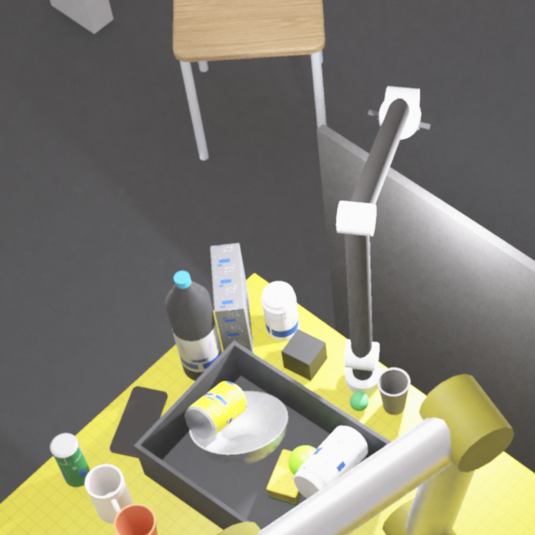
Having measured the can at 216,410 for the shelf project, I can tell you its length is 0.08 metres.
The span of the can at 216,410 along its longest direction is 0.08 metres.
